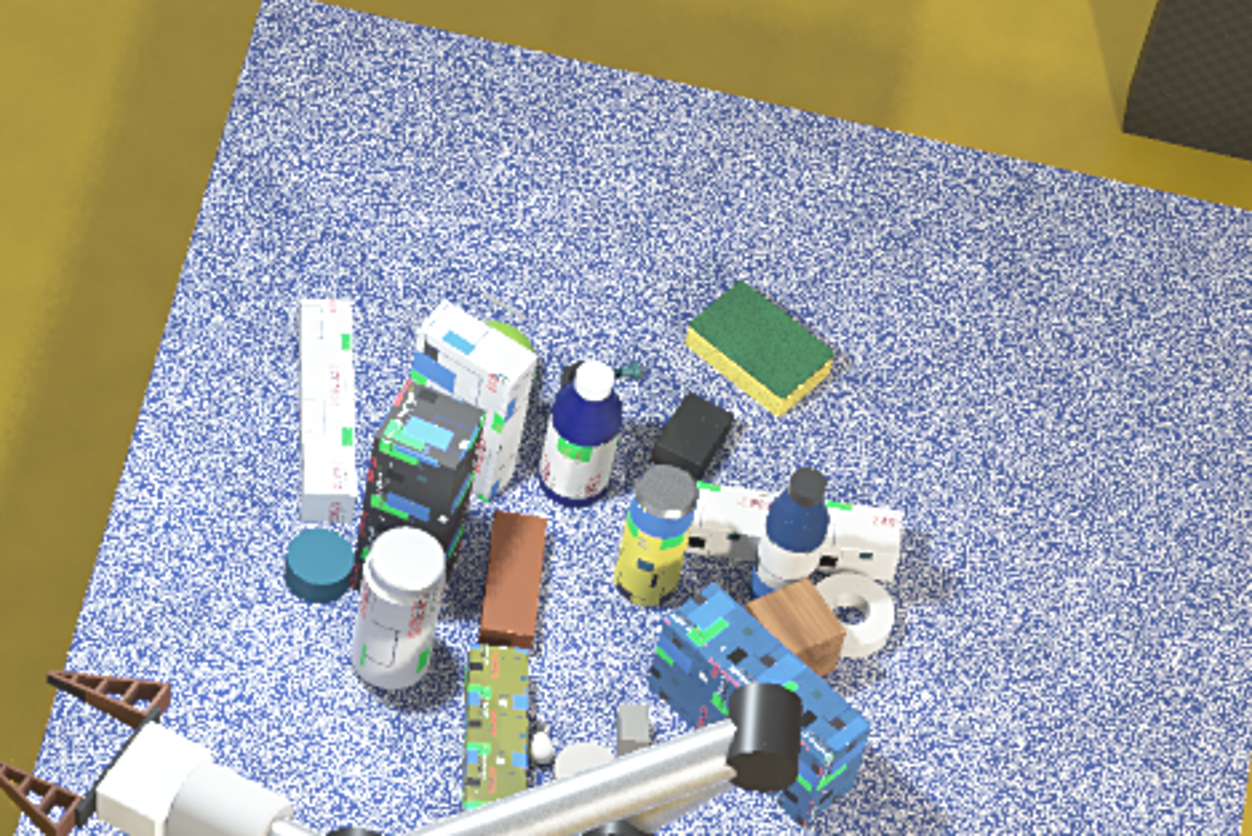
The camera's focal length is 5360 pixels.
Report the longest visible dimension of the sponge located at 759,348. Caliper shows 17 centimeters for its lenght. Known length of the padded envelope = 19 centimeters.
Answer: 17 centimeters.
